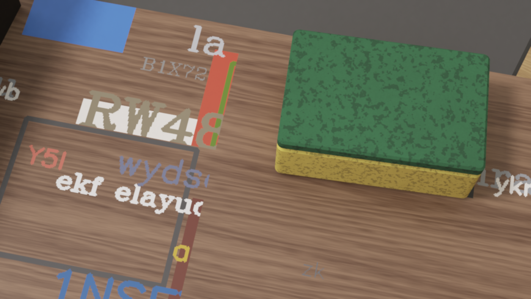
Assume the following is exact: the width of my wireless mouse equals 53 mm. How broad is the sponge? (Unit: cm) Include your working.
Depth ≈ 37.7 cm
Edges: (283, 100), (486, 128)
Span in the image = √((486 - 283)² + (128 - 100)²) = 205 px
Focal length ≈ 910 px
Actual span = depth · span in the image / focal length = 37.7 · 205 / 910 = 8.5 cm
